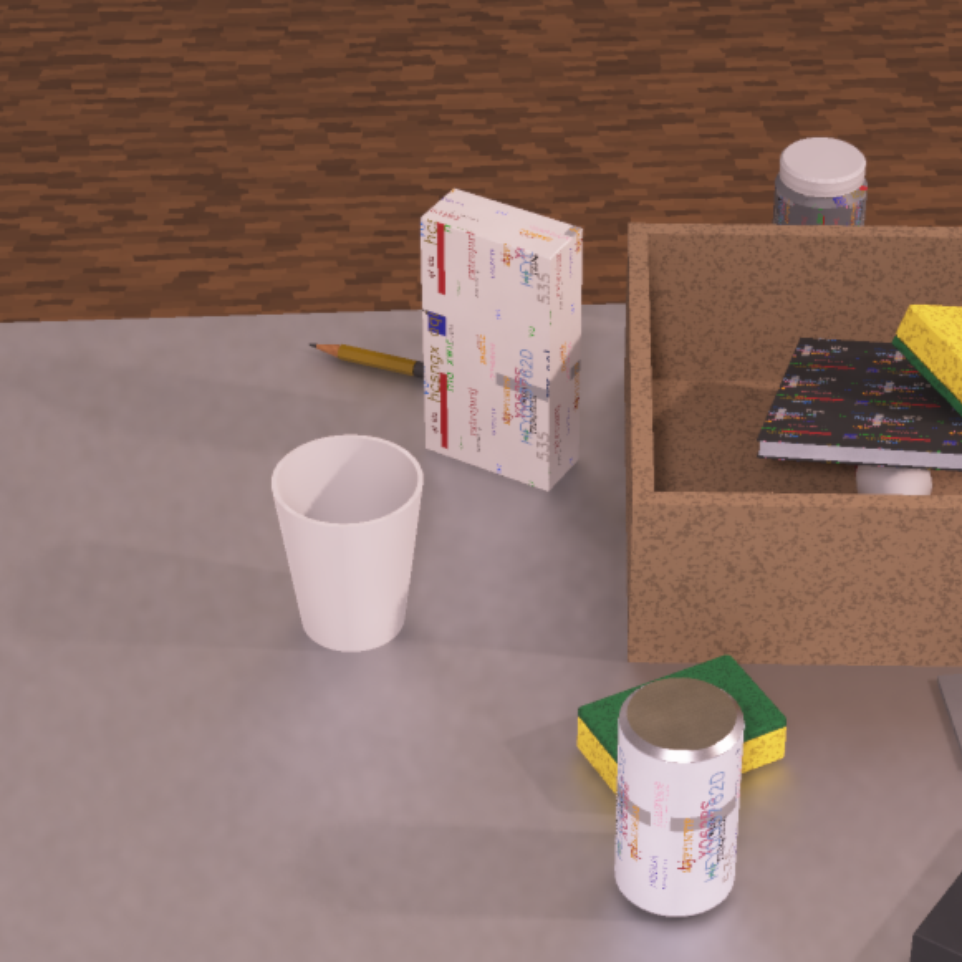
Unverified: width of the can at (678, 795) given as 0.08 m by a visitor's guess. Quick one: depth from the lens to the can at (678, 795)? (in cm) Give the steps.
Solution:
Actual size ≈ 6.5 cm
Edges: (616, 795), (739, 798)
Size in the image = √((739 - 616)² + (798 - 795)²) = 123 px
Focal length ≈ 2980 px
Depth = focal length × actual size / size in the image = 2980 × 6.5 / 123 = 157.5 cm
